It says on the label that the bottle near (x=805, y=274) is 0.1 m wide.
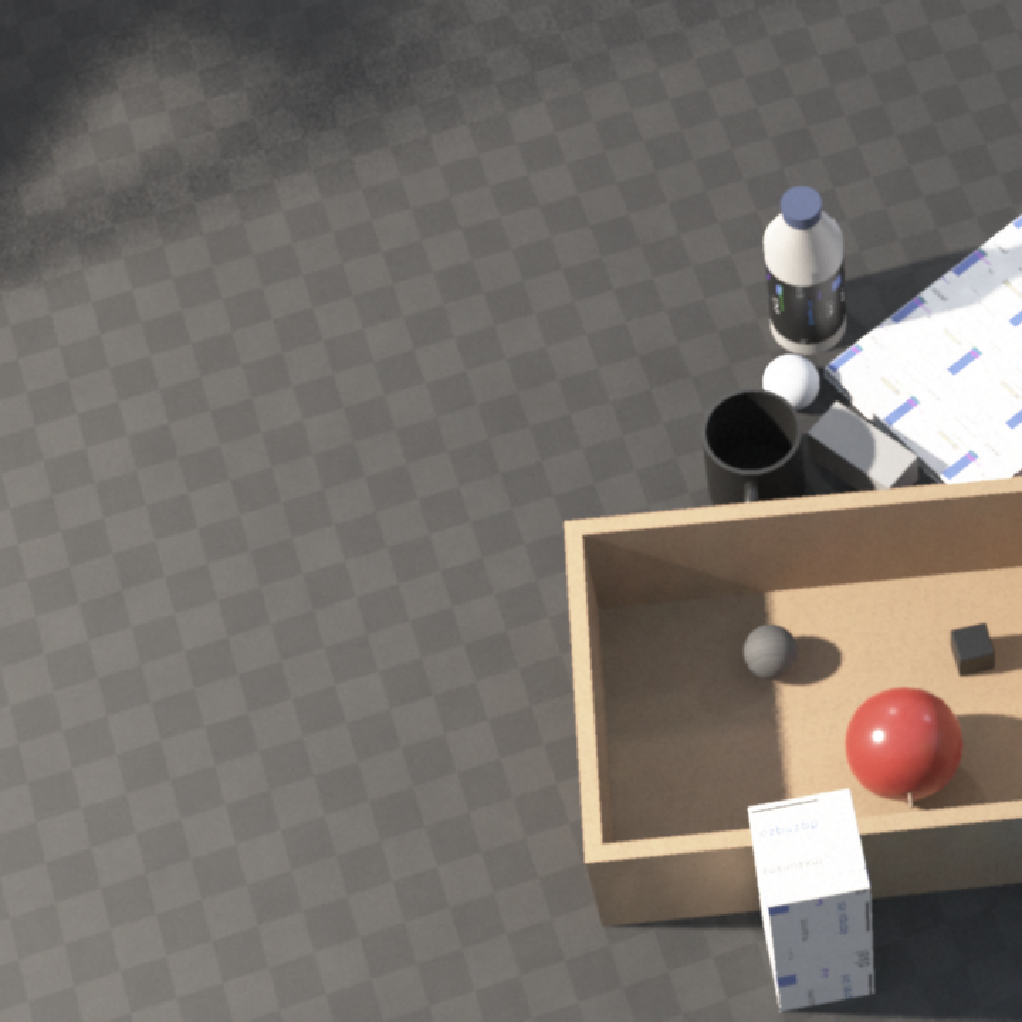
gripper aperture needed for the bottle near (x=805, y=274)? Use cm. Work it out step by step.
Physical size ≈ 10.0 cm (your figure)
No estimate is needed, so the answer is 10.0 cm.
